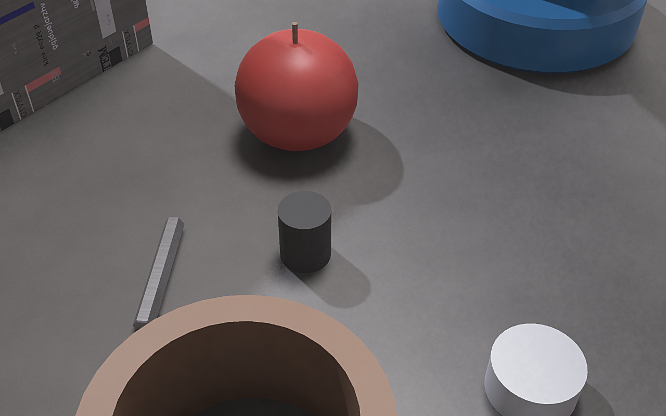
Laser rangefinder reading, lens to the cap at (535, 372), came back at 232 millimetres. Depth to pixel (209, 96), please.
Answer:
342 millimetres
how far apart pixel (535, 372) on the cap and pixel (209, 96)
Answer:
180 millimetres
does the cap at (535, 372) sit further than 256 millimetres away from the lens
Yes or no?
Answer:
no
